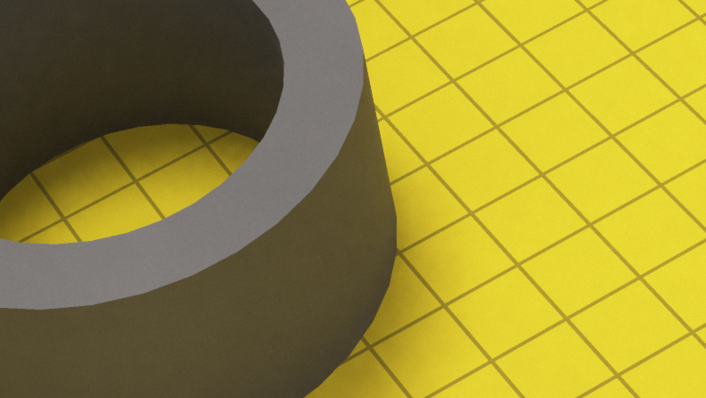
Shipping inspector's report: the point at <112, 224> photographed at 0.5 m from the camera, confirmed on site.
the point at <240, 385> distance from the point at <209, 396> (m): 0.006
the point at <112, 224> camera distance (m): 0.5
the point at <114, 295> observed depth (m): 0.422
